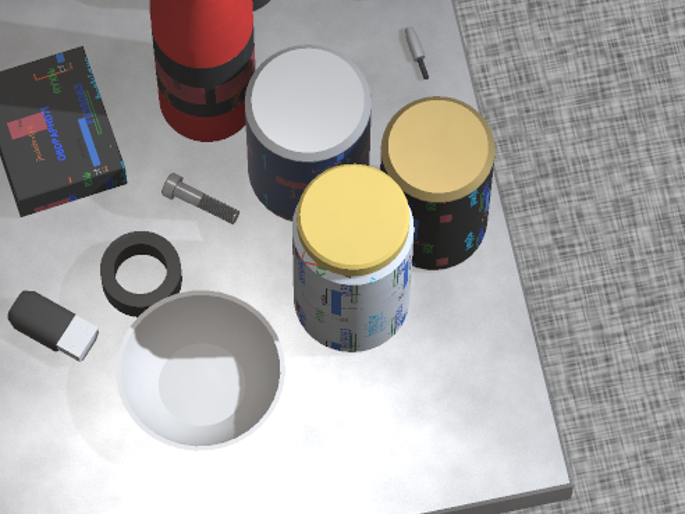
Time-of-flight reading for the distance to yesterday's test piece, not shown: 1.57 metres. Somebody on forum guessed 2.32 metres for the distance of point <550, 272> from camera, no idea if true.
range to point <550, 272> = 3 metres
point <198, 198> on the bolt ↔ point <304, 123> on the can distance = 0.12 metres
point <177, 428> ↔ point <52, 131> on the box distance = 0.2 metres
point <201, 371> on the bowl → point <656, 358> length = 0.73 metres
